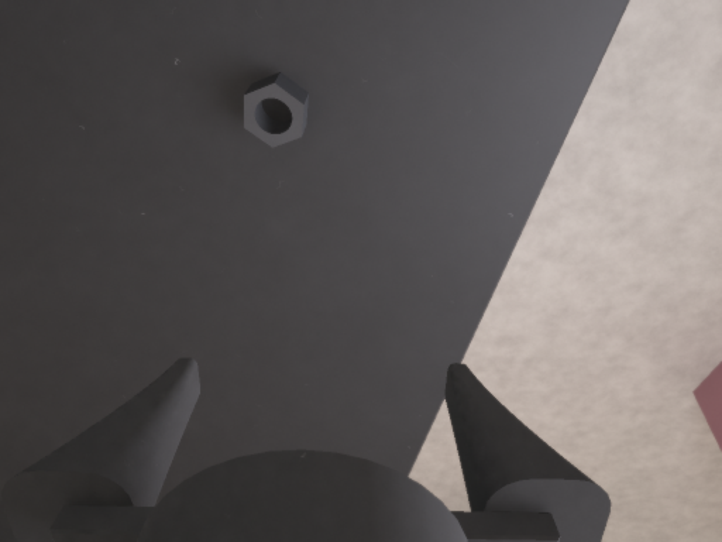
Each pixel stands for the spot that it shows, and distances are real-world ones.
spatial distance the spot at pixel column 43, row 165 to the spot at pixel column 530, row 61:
29.9 cm
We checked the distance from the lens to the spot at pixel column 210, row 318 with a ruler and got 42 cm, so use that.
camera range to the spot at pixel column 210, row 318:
42 cm
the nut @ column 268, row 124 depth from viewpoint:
30.5 cm
